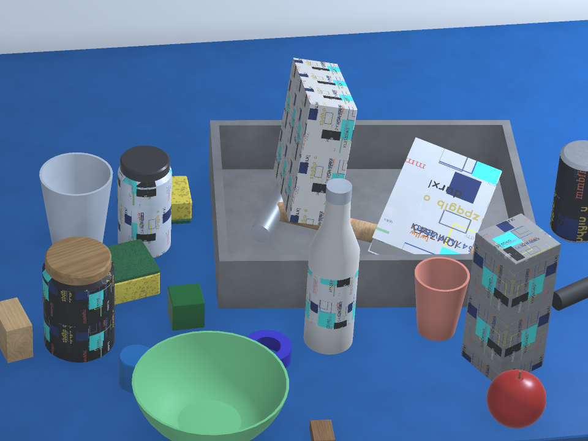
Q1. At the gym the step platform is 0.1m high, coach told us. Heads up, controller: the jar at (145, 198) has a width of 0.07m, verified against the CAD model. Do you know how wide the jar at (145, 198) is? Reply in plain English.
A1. According to the information above, 0.07m.

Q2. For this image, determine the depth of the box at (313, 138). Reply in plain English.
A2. 2.86m.

